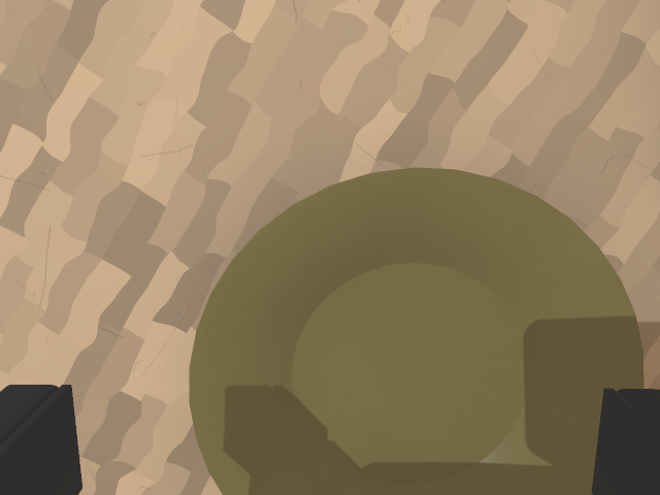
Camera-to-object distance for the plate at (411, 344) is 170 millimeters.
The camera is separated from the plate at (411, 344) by 170 millimeters.
